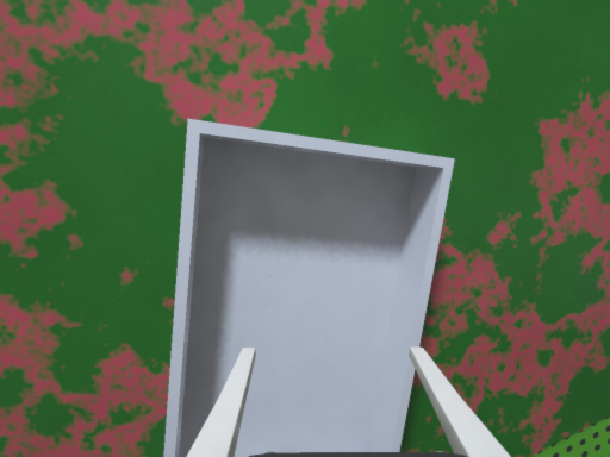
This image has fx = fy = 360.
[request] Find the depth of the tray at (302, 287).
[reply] roughly 179 millimetres
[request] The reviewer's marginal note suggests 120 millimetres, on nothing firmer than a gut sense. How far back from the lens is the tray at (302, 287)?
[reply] roughly 179 millimetres
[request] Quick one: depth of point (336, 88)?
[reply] roughly 168 millimetres
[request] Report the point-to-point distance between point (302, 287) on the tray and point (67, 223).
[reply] roughly 109 millimetres
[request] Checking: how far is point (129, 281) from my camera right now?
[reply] roughly 164 millimetres
